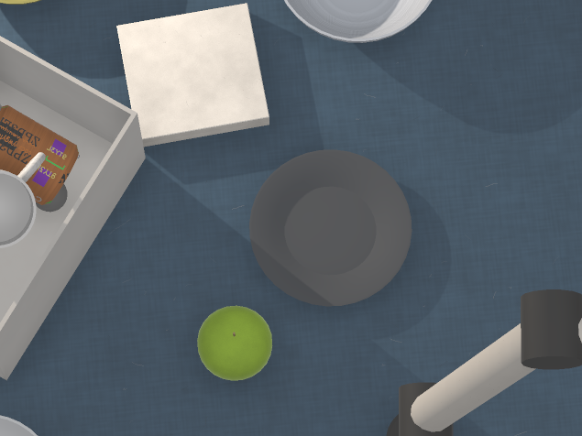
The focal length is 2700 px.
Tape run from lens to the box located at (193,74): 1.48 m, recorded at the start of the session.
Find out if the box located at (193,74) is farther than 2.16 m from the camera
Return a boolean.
False

